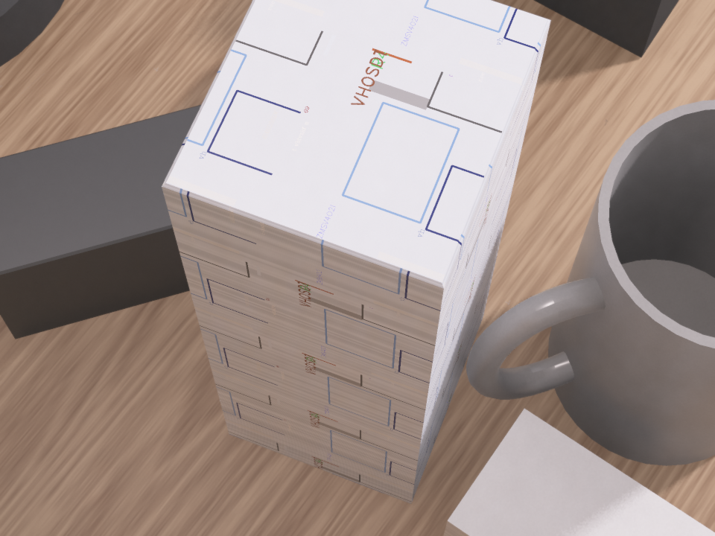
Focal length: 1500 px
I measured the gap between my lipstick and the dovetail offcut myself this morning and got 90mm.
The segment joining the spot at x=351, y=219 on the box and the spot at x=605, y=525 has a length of 167mm.
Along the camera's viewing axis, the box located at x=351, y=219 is 322mm out.
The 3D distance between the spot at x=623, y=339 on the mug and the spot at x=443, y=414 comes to 87mm.
